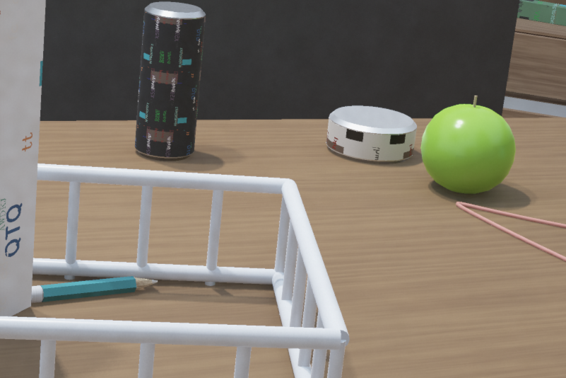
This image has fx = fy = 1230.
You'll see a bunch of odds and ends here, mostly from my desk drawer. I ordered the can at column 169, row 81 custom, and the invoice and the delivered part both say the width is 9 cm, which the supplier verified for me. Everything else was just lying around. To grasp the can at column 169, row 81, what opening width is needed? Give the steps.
Actual span ≈ 9.0 cm (given)
So the width is 9.0 cm.
